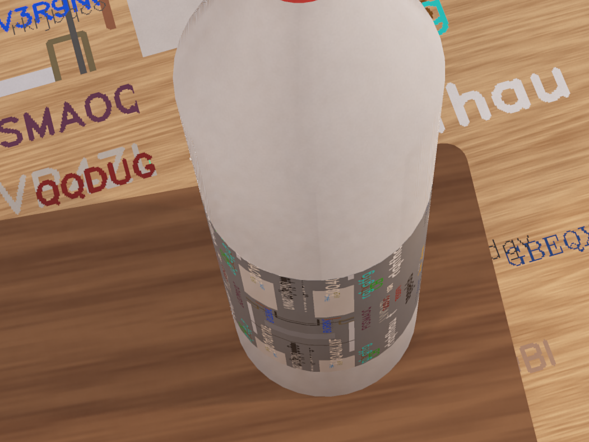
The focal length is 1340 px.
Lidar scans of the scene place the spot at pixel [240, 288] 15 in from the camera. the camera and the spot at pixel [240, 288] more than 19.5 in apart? No
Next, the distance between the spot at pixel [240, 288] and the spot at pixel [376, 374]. About 3.3 in
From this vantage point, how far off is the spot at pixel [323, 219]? About 12.3 in
